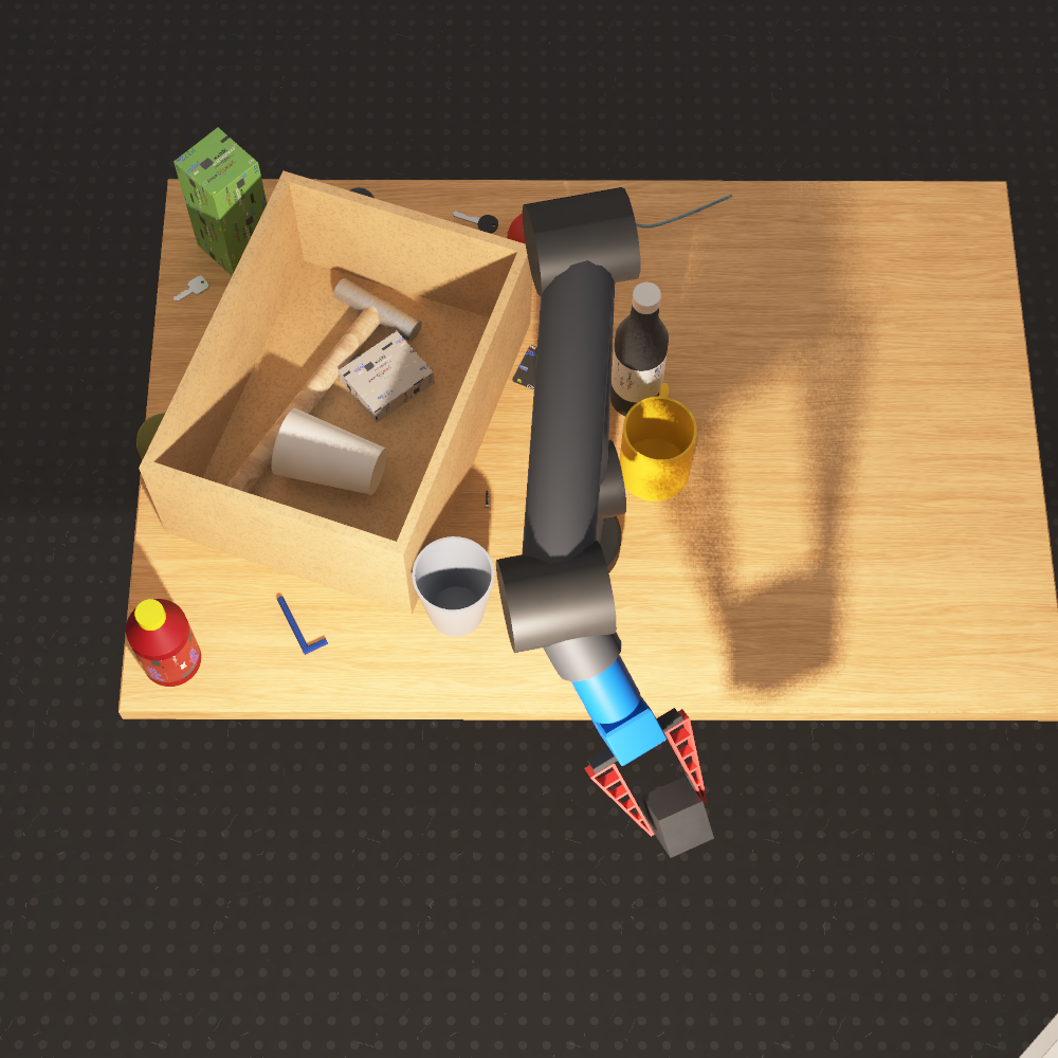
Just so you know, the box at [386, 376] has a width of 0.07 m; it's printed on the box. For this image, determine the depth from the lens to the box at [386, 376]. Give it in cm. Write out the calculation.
Physical span ~ 7.0 cm (your figure)
Opposite edges: (356, 397), (418, 354)
Span in pixels = sqrt((418 - 356)**2 + (397 - 354)**2) = 75 px
Focal length ~ 1900 px
Depth = focal length * physical span / span in pixels = 1900 * 7.0 / 75 = 177.3 cm
